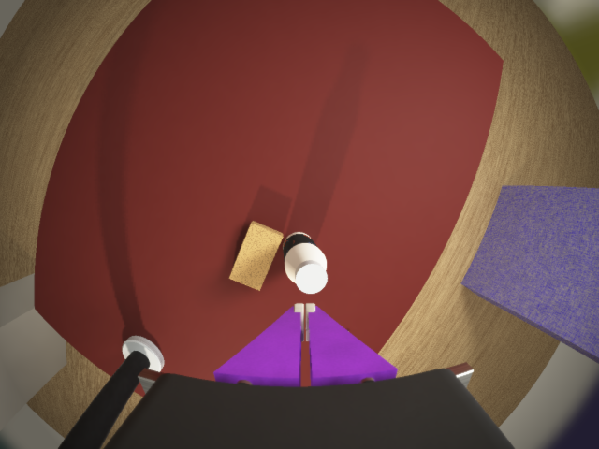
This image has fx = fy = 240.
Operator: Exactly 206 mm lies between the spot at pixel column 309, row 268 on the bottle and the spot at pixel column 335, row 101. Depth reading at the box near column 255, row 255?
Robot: approx. 253 mm
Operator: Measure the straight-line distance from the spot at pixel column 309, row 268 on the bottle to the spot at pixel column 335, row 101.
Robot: 206 mm
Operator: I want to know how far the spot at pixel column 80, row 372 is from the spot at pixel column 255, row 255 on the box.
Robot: approx. 1742 mm
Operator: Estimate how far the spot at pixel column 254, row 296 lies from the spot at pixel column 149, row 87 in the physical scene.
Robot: approx. 307 mm
